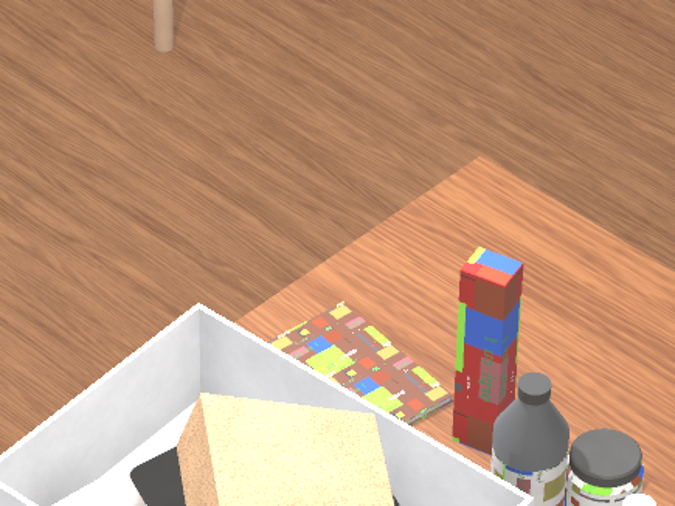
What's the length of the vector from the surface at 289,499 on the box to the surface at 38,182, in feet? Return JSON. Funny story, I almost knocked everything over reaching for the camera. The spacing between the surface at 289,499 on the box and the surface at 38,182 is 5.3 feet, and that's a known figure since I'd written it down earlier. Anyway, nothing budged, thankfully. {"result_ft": 5.3}
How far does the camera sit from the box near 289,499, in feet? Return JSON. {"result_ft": 8.2}
